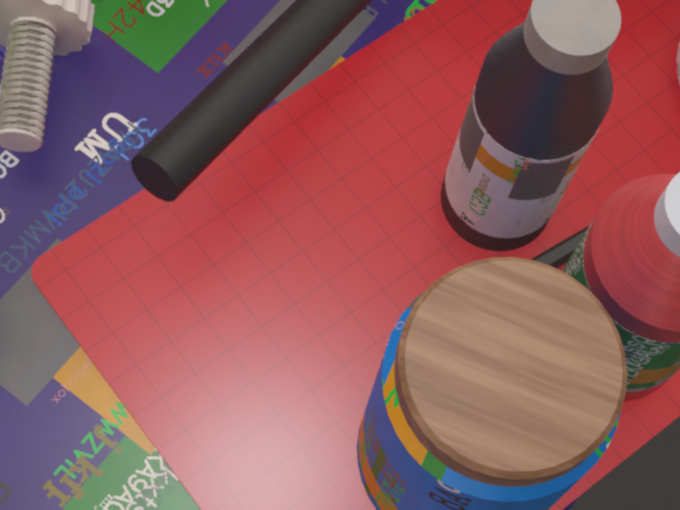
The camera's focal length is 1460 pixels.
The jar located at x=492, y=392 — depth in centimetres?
45.6 cm
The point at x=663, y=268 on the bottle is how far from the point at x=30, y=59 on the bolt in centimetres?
26.8 cm
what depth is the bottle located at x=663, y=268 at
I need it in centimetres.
49.1 cm
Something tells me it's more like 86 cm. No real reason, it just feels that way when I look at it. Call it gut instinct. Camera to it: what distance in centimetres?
49.1 cm
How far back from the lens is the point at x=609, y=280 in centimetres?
50.5 cm
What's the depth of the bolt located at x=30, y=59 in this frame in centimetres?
59 cm
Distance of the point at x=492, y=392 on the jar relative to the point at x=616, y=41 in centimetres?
25 cm
